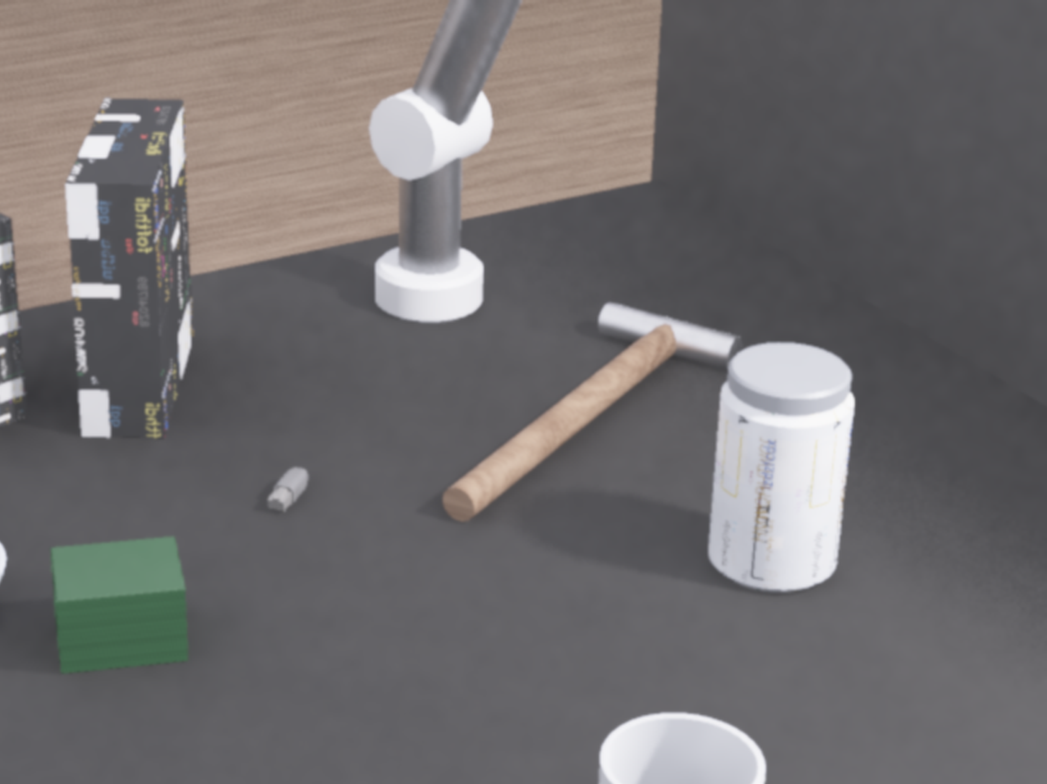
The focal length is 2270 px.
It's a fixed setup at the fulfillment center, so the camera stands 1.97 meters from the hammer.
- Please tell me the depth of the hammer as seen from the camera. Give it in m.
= 1.97
